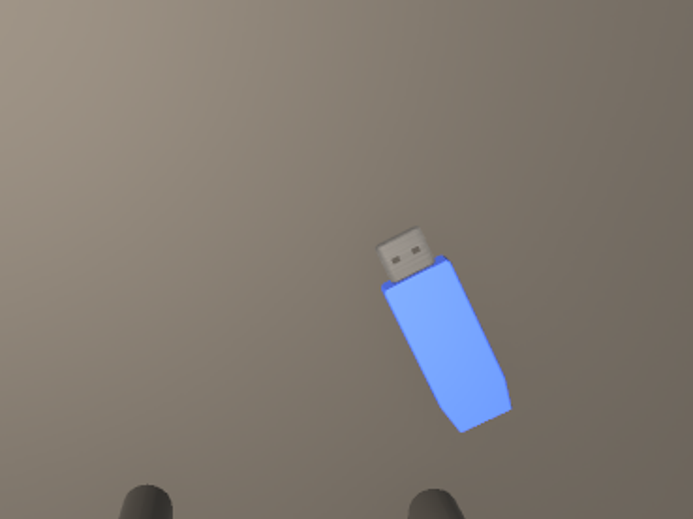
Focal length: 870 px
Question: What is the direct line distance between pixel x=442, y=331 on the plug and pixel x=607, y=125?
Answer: 4.4cm

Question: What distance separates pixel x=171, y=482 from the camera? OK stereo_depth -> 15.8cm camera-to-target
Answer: 15.8cm

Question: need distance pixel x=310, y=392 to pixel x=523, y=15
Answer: 7.3cm

